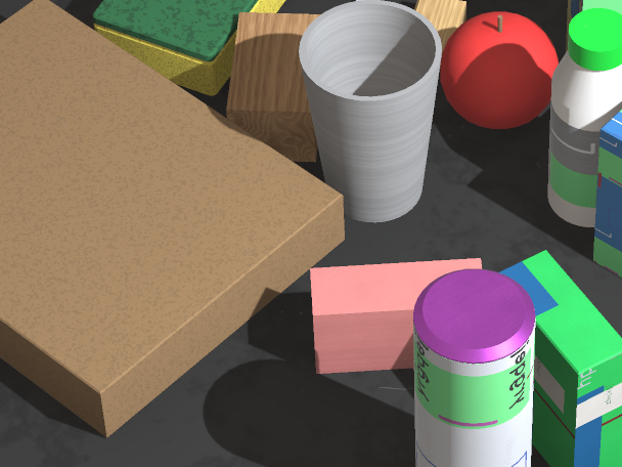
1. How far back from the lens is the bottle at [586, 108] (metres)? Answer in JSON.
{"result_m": 1.38}
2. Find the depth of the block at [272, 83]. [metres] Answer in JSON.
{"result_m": 1.47}
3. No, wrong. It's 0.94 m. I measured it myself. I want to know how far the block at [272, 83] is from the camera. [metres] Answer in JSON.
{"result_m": 0.94}
